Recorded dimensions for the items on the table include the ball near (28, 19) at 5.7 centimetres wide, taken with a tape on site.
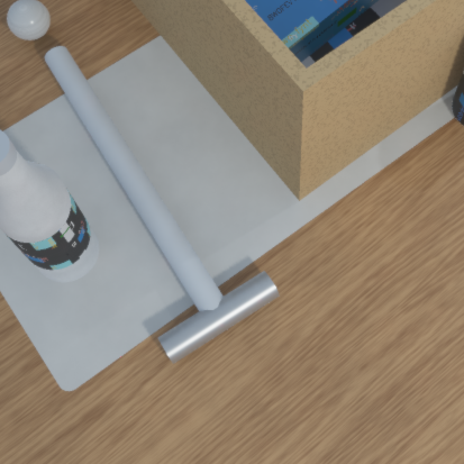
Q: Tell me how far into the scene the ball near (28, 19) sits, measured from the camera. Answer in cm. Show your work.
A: Real span = 5.7 cm (given)
Opposite edges: (13, 4), (43, 34)
Span in pixels = sqrt((43 - 13)^2 + (34 - 4)^2) = 42 px
Focal length ≈ 840 px
Depth = focal length * real span / span in pixels = 840 * 5.7 / 42 = 114.0 cm
